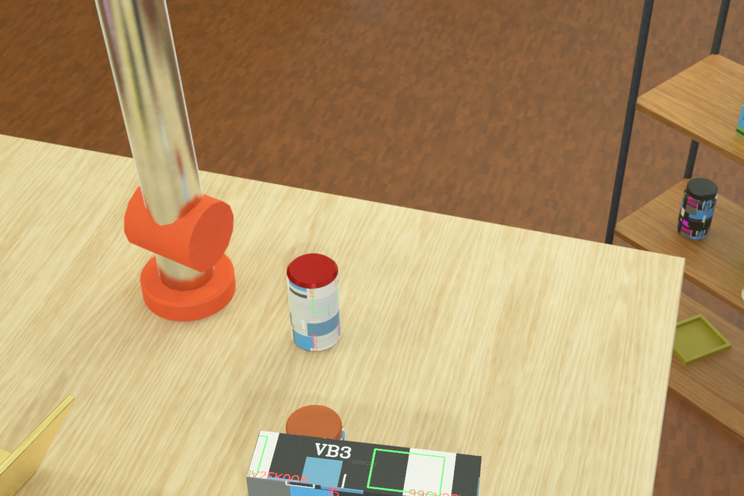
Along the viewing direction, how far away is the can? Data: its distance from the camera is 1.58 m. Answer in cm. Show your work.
Depth ~ 158.0 cm, as given
Answer: 158.0 cm
